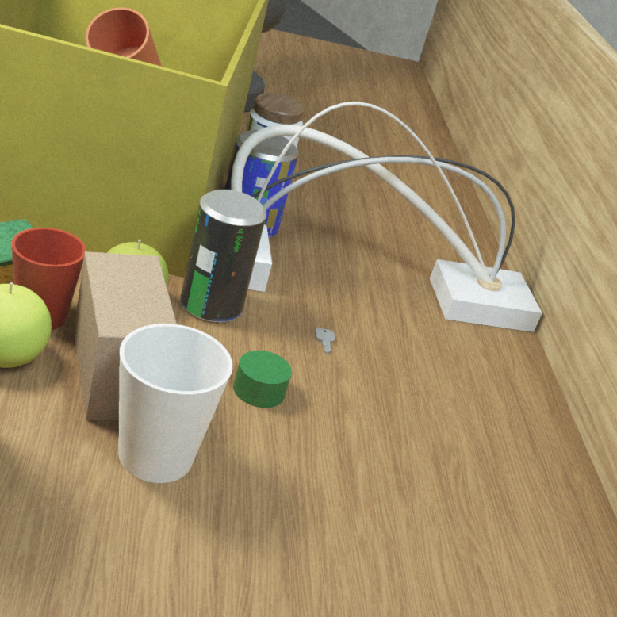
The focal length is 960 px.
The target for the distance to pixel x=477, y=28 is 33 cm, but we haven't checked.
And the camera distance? 154.7 cm
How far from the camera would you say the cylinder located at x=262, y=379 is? 87 cm
